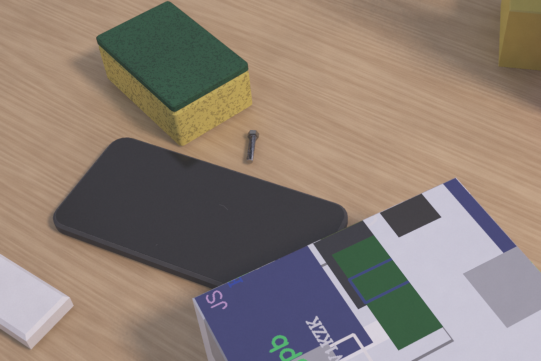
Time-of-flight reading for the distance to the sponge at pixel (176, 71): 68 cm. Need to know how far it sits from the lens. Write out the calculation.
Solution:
Distance = 68.0 cm, as given
There's nothing to calculate: the depth is 68.0 cm.
